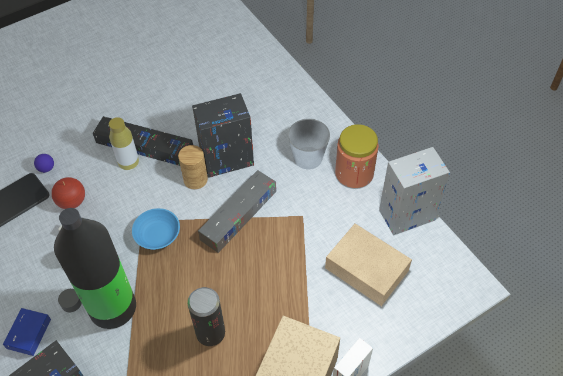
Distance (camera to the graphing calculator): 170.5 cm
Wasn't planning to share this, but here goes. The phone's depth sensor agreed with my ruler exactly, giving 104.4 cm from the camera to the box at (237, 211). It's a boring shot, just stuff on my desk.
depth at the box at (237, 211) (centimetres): 104.4
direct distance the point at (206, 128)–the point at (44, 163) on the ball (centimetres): 27.7
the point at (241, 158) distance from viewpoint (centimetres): 110.3
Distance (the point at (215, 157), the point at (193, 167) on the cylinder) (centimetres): 4.2
